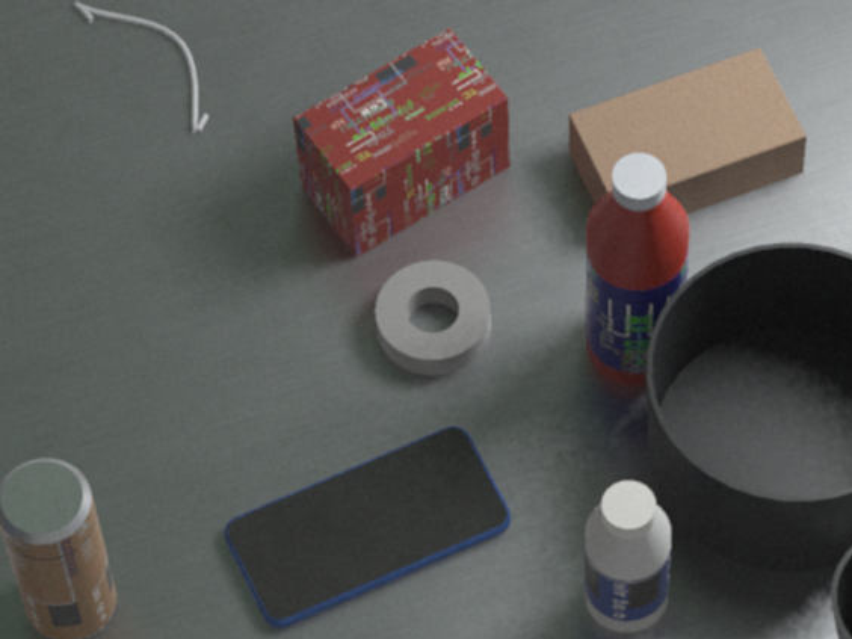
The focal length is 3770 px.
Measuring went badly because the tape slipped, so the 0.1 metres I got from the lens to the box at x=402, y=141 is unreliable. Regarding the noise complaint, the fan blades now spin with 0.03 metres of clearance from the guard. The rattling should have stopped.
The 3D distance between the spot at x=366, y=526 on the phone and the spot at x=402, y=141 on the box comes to 0.23 metres.
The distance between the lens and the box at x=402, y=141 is 2.25 metres.
